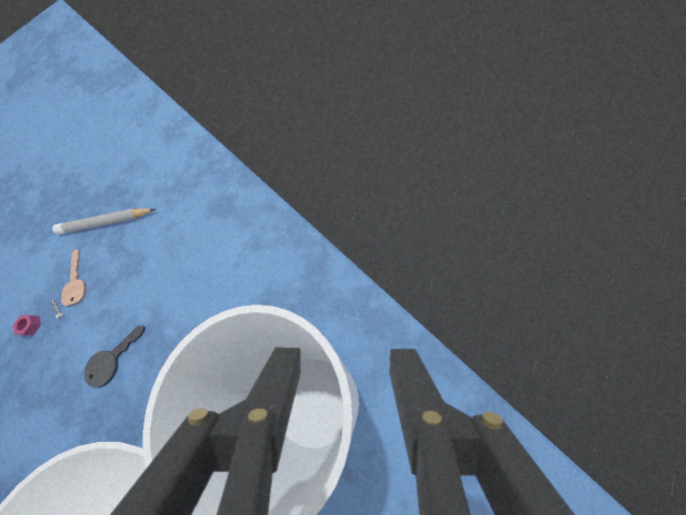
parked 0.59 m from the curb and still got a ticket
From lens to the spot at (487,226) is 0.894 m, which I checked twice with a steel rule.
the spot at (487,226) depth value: 0.894 m
